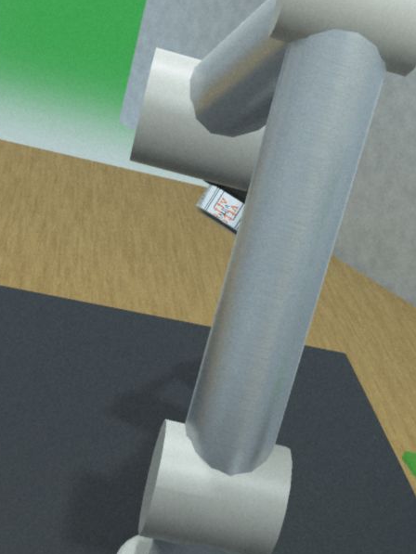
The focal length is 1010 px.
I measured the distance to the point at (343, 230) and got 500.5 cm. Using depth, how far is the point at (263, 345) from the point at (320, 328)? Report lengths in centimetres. Straight line: 325.1 cm.
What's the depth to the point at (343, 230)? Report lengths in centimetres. That's 500.5 cm.
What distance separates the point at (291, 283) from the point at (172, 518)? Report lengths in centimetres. 24 cm
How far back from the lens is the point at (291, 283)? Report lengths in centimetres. It's 87.5 cm away.
